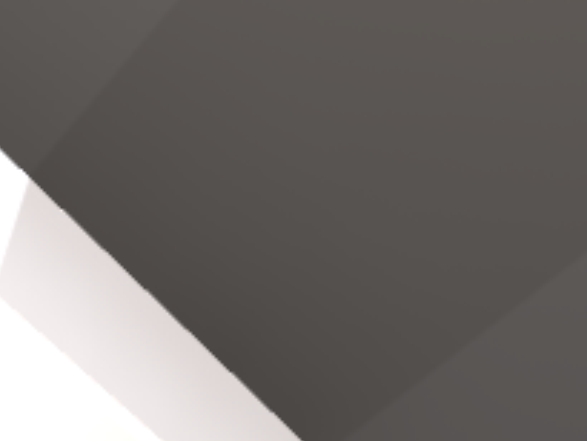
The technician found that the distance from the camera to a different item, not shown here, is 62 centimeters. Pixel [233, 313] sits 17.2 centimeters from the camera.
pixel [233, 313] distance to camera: 17.2 centimeters
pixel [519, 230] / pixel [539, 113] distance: 1.9 centimeters
